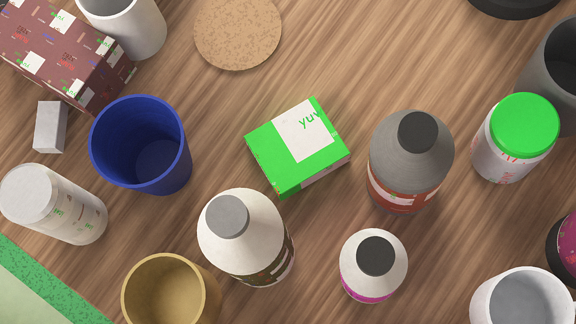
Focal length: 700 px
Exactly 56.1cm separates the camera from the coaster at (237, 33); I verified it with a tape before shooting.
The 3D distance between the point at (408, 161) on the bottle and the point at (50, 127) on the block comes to 28.5cm.
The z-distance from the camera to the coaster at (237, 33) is 56.1cm.
